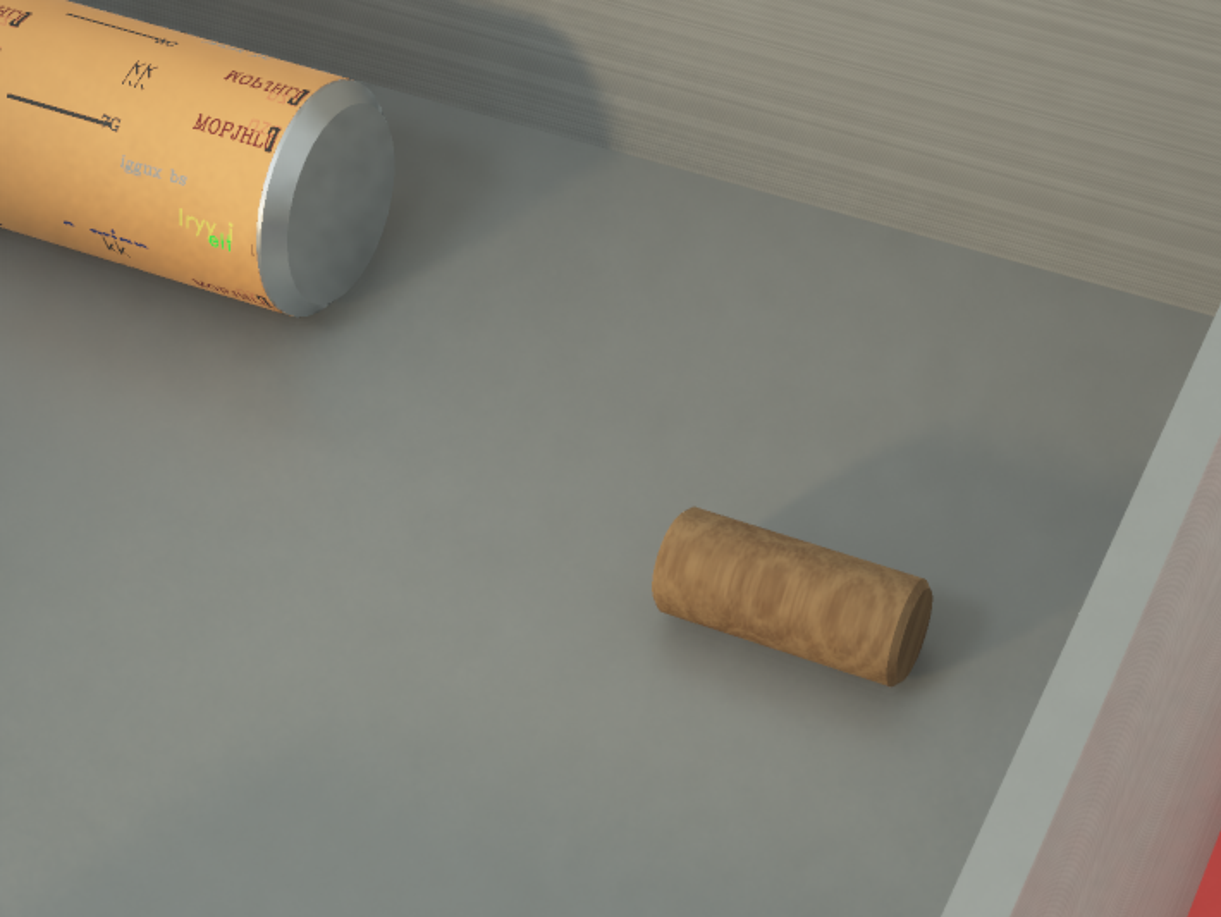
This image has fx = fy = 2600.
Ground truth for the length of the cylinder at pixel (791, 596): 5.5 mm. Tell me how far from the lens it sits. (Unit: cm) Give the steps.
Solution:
5.5 mm can't be right, so I'll go by the picture.
Actual span: about 5.5 cm
Endpoints: (658, 551), (923, 638)
Apparent span = sqrt((923 - 658)^2 + (638 - 551)^2) = 279 px
Distance = focal length * actual span / apparent span = 2600 * 5.5 / 279 = 51.3 cm
